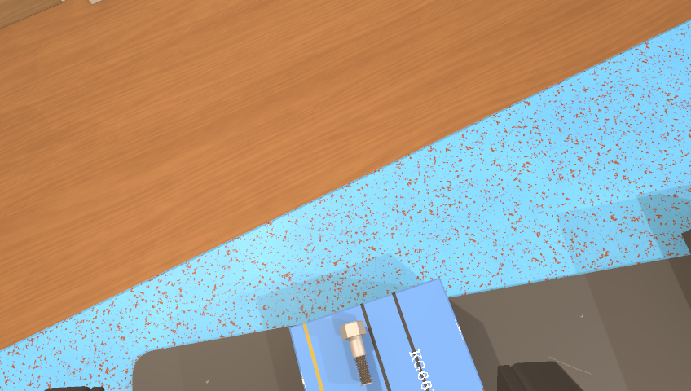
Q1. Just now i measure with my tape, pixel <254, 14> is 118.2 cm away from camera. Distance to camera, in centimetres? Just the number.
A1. 118.2

